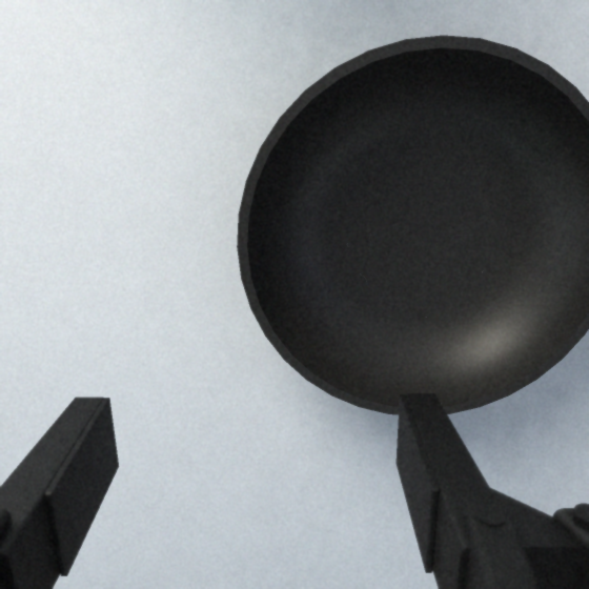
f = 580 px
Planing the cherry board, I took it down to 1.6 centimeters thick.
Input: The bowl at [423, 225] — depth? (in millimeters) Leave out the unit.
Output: 188
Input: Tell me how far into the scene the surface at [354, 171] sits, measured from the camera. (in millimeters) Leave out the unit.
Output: 183
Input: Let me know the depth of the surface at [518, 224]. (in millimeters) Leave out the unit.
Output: 187
